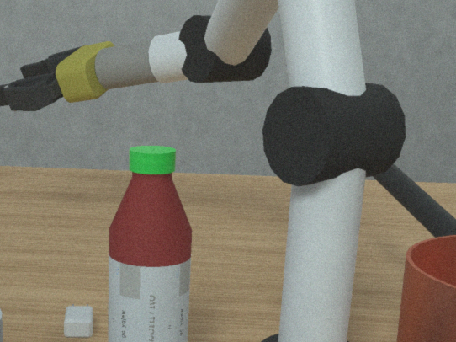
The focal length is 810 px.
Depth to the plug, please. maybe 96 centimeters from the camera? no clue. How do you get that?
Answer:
Physical span: about 2.3 cm
Edges: (64, 320), (92, 320)
Span in pixels = 92 - 64 = 28 px
Depth = focal length * physical span / span in pixels = 810 * 2.3 / 28 = 66.5 cm
